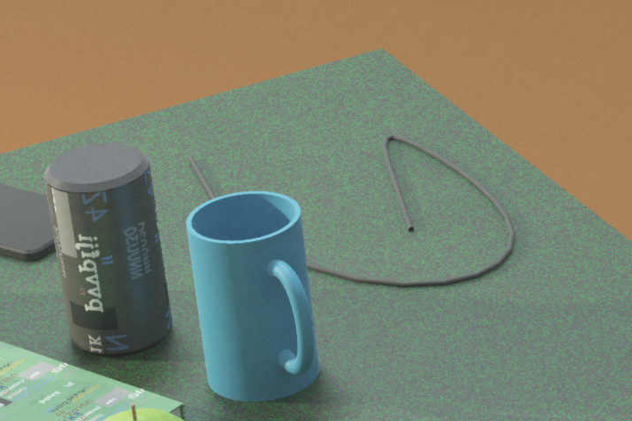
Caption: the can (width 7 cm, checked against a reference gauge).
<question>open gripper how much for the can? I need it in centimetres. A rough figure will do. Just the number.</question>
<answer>7</answer>
